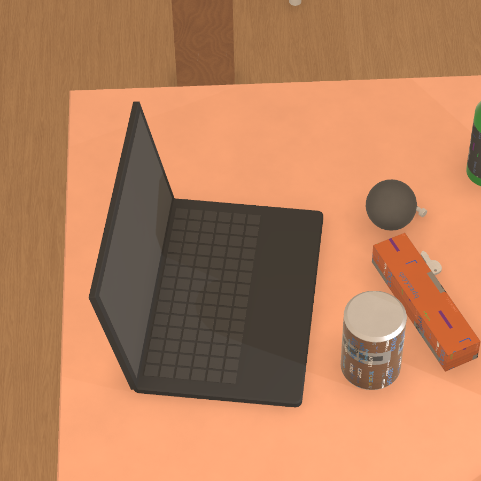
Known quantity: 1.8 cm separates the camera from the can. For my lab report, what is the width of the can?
Approximately 0.07 metres.
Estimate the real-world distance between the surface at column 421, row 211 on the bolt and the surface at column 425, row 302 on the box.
approx 0.17 metres
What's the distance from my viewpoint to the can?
1.8 cm can't be right. It looks like about 1.8 metres.
